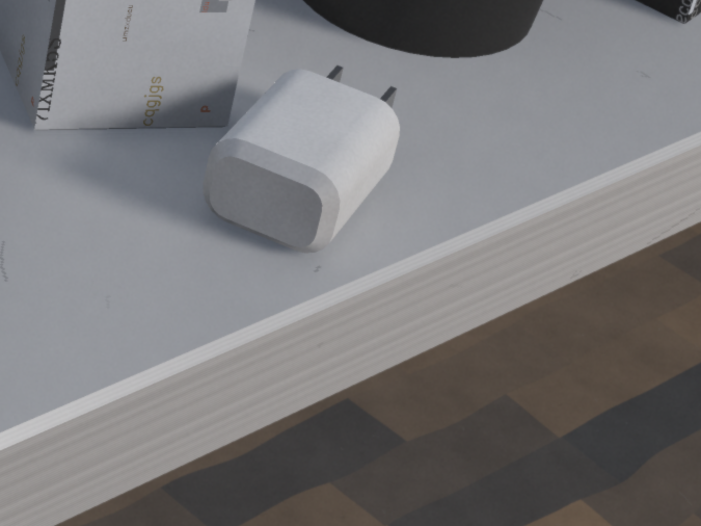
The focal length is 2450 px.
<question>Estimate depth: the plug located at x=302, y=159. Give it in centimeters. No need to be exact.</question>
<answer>48 cm.</answer>
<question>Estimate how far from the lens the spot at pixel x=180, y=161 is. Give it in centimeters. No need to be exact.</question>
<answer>51 cm.</answer>
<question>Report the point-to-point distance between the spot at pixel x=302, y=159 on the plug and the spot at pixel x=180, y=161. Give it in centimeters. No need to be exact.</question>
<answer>4 cm.</answer>
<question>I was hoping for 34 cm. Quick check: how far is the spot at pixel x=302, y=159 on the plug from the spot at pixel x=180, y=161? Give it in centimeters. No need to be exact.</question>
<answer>4 cm.</answer>
